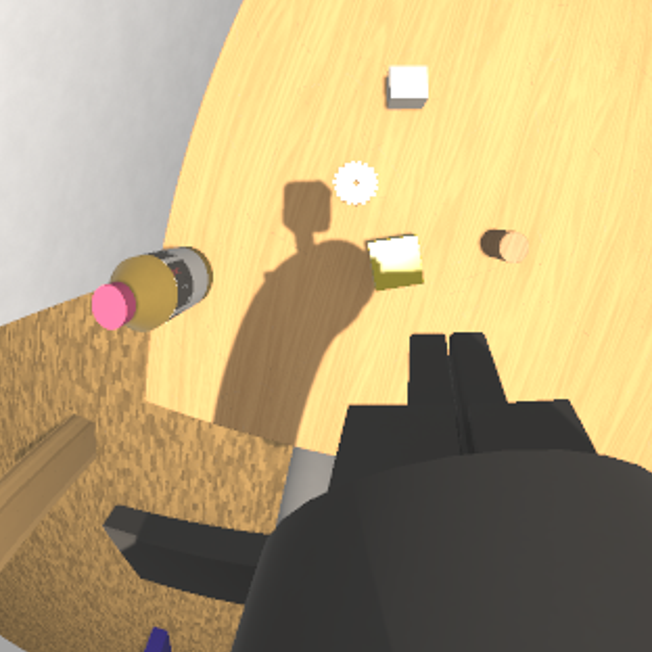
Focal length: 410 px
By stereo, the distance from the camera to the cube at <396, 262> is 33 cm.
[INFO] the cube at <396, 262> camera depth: 33 cm.
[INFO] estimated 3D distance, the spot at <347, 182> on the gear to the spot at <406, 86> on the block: 9.9 cm.
